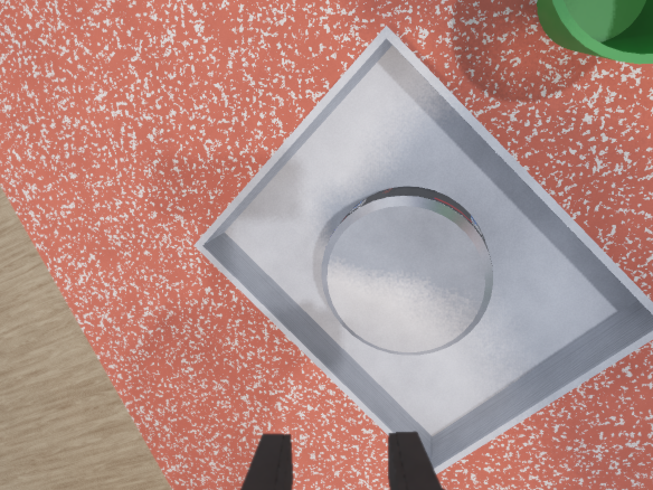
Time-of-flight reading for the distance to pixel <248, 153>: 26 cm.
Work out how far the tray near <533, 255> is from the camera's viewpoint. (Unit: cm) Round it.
~24 cm

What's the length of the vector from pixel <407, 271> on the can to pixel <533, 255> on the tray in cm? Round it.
~7 cm

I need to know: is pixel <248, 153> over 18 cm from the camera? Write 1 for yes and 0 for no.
1

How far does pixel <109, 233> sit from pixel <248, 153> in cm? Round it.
~11 cm

